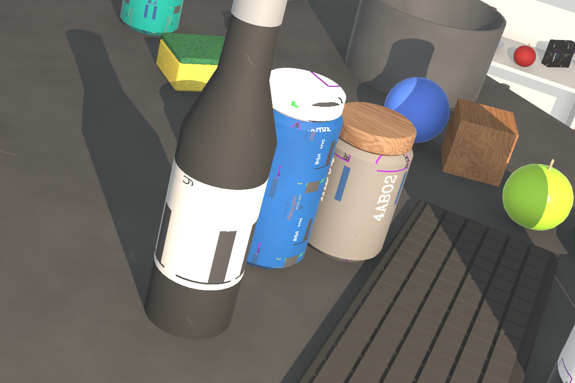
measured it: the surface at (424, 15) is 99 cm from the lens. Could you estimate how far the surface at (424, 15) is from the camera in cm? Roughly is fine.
No need to estimate: it's 99 cm.

